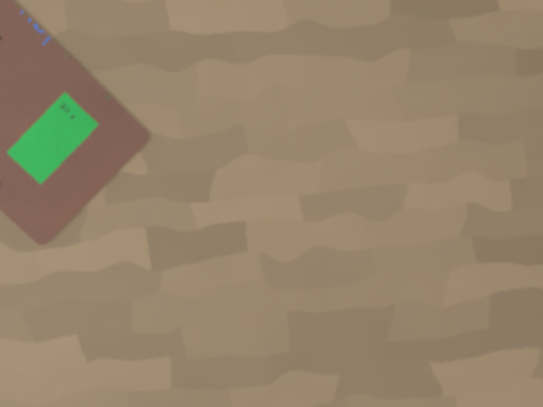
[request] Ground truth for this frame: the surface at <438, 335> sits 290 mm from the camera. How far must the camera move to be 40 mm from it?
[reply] 250 mm.
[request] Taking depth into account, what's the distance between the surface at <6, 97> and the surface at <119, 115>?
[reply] 38 mm.
